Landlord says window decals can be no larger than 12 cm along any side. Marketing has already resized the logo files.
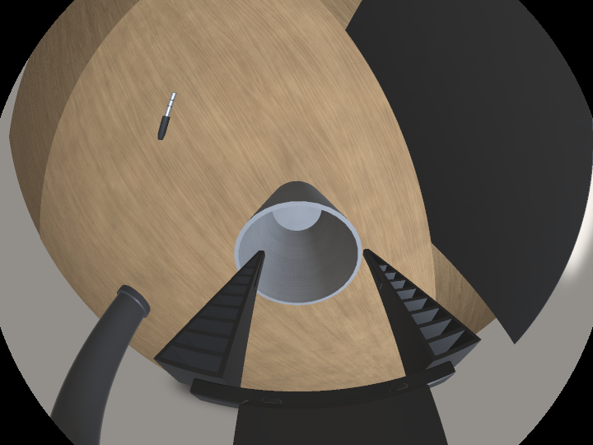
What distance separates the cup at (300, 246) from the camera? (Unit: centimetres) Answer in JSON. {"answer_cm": 20.9}
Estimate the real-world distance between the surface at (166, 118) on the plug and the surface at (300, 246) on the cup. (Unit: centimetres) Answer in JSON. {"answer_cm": 21.3}
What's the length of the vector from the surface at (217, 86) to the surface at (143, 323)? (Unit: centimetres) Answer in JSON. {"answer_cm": 56.2}
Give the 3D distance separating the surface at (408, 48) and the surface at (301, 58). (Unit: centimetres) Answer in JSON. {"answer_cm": 54.8}
